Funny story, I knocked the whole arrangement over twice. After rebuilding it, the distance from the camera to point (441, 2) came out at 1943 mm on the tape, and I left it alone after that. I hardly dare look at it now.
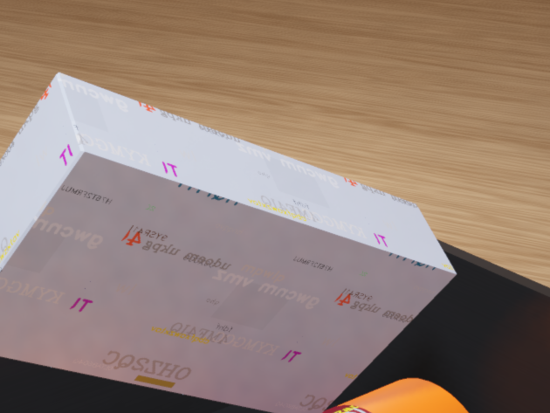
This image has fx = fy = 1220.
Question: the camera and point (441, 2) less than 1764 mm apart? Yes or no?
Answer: no

